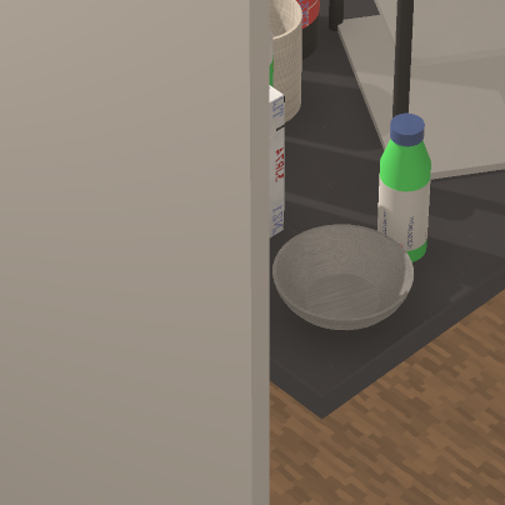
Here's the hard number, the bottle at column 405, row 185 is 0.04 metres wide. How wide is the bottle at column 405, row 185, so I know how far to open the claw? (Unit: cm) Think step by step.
Physical size ≈ 4.0 cm (from the question)
So the width is 4.0 cm.
